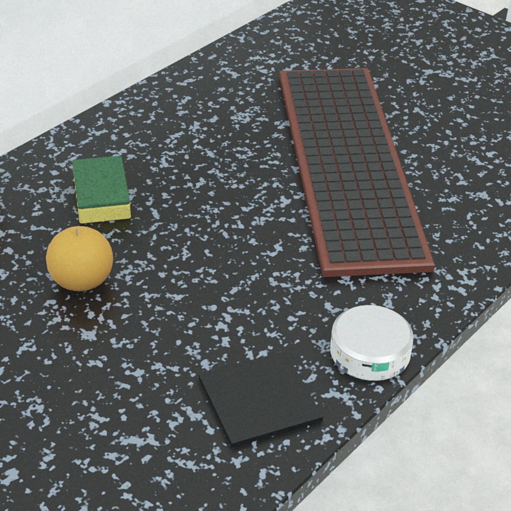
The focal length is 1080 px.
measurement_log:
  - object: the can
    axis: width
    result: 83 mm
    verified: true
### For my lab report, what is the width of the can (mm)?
83 mm

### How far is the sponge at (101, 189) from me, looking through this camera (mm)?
1307 mm

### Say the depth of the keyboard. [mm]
1360 mm

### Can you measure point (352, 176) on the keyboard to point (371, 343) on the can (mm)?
313 mm

